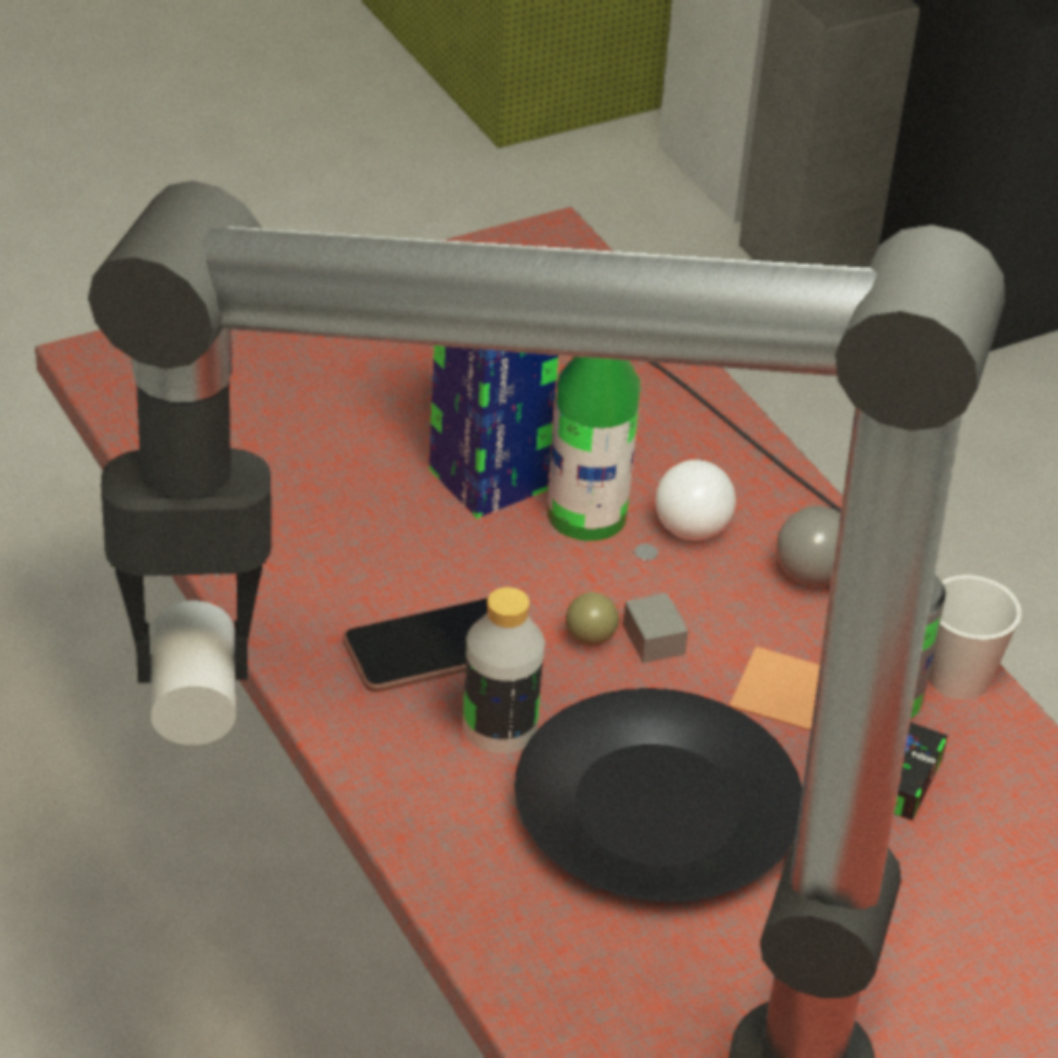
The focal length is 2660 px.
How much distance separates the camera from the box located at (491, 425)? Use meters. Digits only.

2.16

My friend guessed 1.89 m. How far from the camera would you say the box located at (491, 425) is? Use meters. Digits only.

2.16

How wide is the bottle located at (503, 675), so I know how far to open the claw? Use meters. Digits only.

0.06

